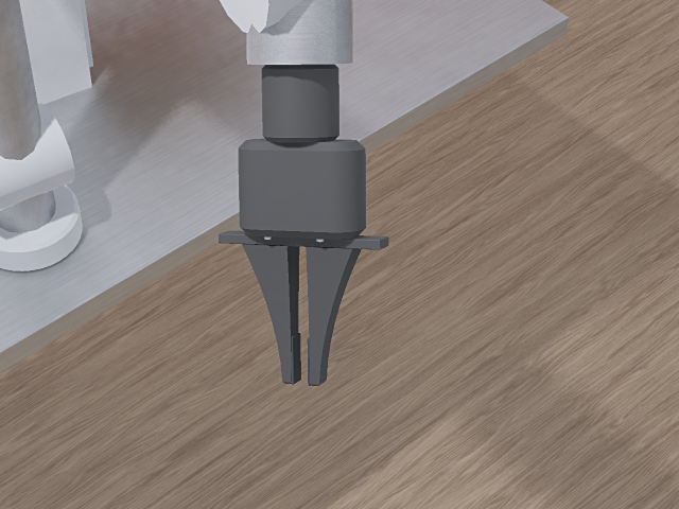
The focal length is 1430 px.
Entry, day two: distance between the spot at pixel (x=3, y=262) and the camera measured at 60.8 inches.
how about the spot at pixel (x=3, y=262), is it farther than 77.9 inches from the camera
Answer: No
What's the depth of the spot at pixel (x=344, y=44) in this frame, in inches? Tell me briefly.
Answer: 36.5 inches from the camera.
